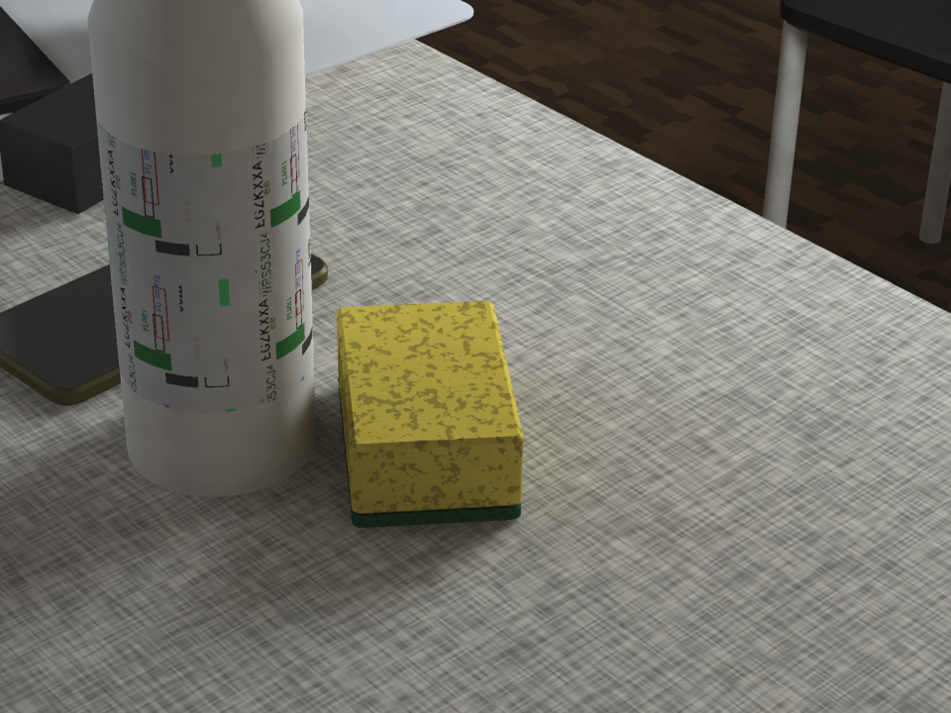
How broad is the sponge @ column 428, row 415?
About 6.7 cm.
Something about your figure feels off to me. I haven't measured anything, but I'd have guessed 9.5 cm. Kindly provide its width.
About 6.7 cm.
